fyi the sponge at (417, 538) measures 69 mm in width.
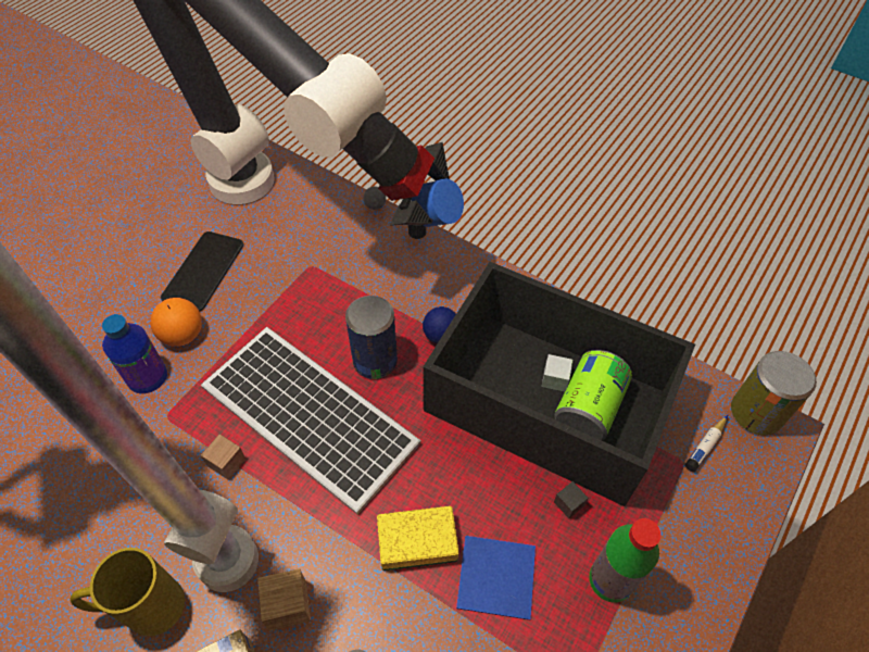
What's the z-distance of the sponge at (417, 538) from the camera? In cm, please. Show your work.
True size = 6.9 cm, as given
Edges: (414, 511), (420, 565)
Size in the image = √((420 - 414)² + (565 - 511)²) = 54 px
Focal length ≈ 710 px
Distance = focal length × true size / size in the image = 710 × 6.9 / 54 = 90.7 cm
